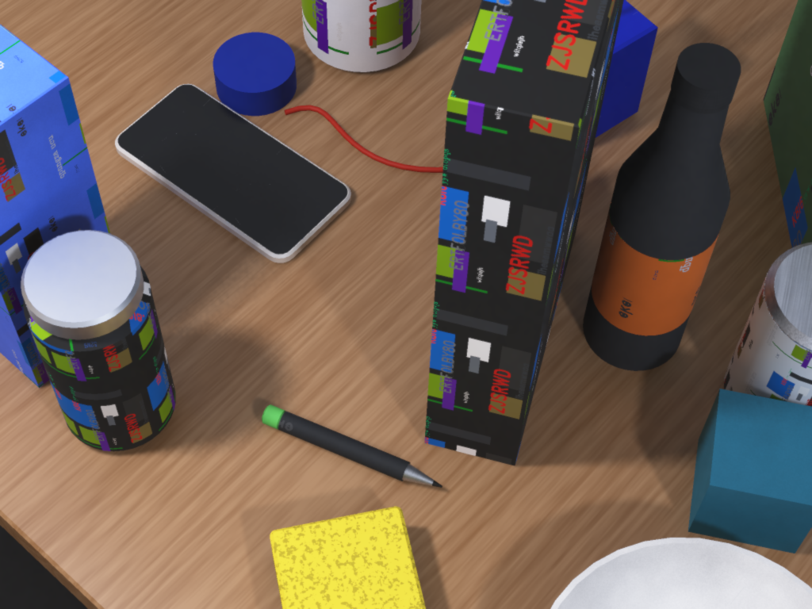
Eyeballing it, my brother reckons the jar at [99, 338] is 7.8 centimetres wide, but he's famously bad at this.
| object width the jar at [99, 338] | 6.3 centimetres |
